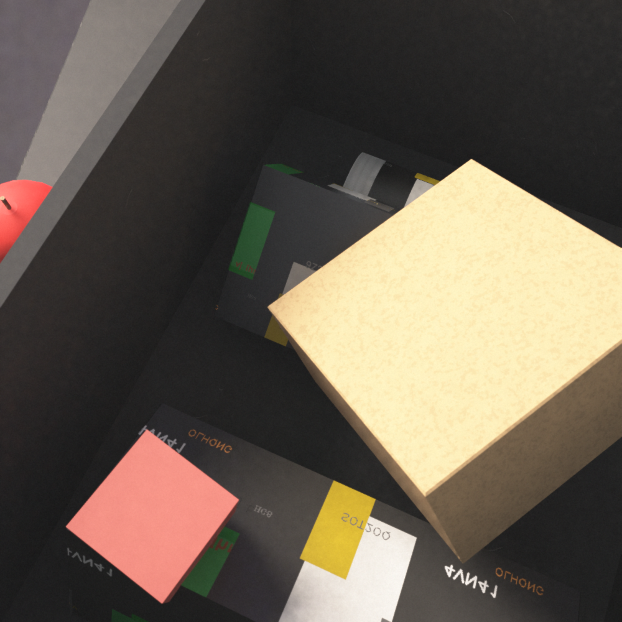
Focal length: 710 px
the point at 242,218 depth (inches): 18
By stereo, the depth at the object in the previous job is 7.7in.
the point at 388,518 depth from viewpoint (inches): 13
